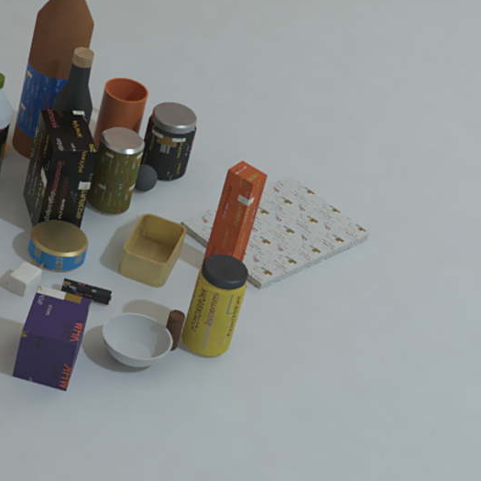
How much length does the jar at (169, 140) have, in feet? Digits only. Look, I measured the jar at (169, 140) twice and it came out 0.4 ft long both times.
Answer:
0.4
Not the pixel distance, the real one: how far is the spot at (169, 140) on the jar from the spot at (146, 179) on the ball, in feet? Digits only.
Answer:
0.2
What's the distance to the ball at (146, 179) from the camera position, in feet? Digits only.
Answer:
9.8
